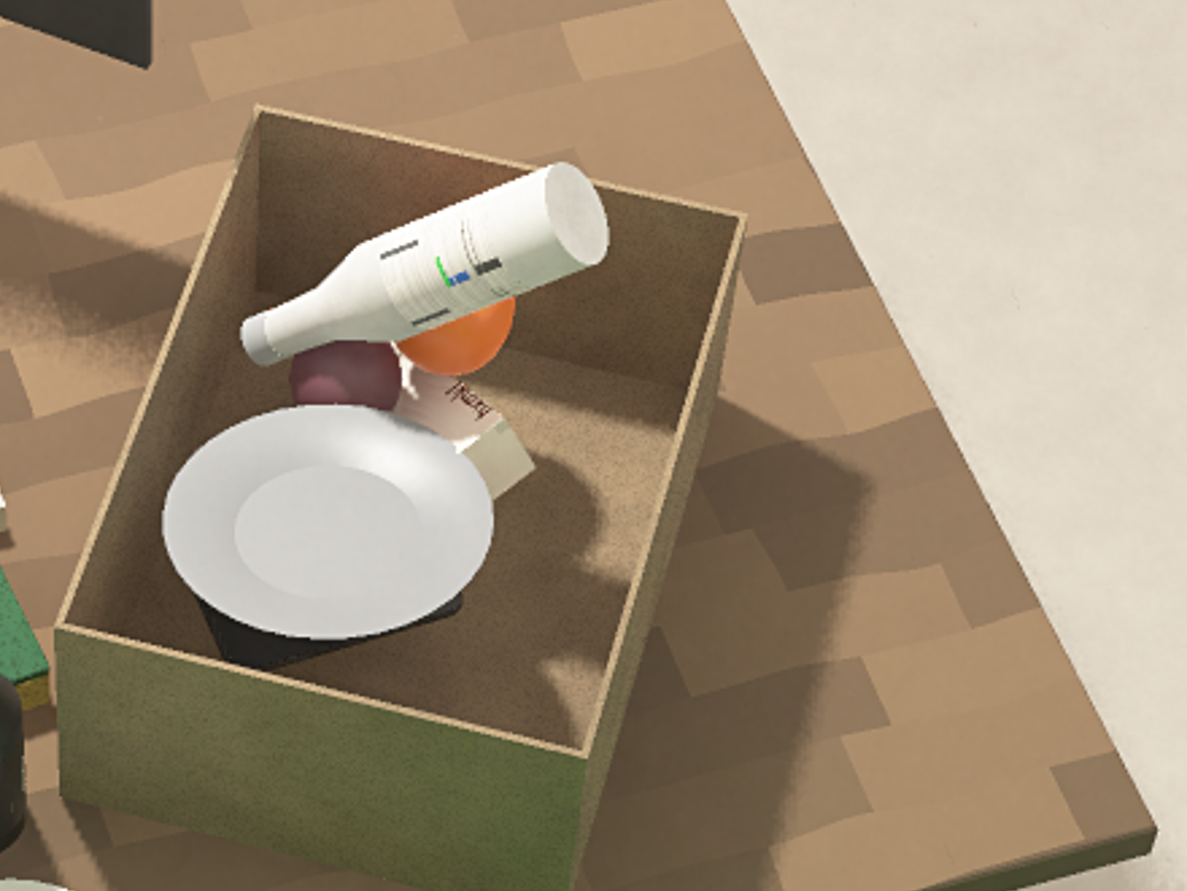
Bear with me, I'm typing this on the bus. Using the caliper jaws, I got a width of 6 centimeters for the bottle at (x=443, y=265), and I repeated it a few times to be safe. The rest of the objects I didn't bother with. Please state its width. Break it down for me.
Real span = 6.0 cm, as given
There's nothing to calculate: the width is 6.0 cm.
